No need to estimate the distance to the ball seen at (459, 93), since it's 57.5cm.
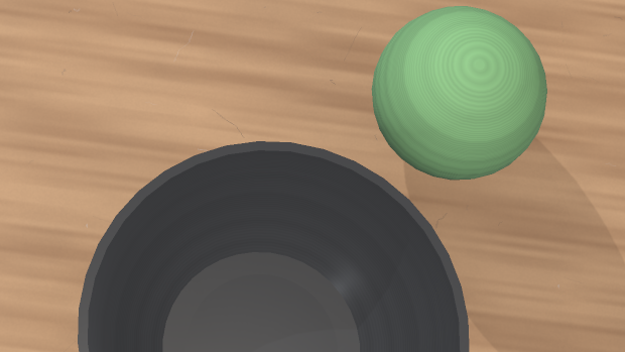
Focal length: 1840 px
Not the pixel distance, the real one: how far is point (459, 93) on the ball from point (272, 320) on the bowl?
9.6cm
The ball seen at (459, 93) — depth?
57.5cm
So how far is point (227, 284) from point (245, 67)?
7.7cm
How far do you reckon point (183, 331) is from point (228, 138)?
6.8cm
